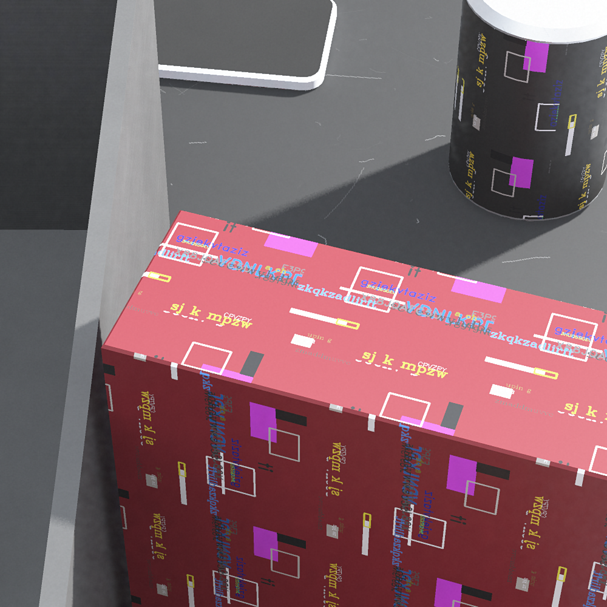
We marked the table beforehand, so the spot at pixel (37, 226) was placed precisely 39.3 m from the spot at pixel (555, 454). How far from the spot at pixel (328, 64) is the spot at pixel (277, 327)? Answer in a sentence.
I get 41.8 cm.
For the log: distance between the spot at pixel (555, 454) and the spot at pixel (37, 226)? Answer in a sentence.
About 39.3 cm, going by the photo. Is 39.3 m a typo?
